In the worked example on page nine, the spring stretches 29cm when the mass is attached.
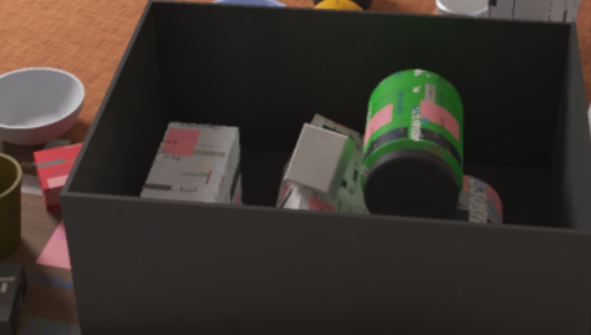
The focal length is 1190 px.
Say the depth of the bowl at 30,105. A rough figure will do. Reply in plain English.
Somewhere near 127cm.

